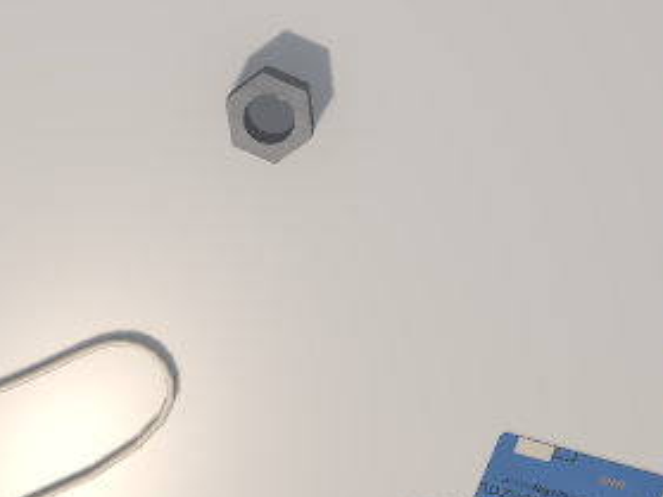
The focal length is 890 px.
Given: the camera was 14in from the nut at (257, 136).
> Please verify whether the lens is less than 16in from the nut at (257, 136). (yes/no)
Yes
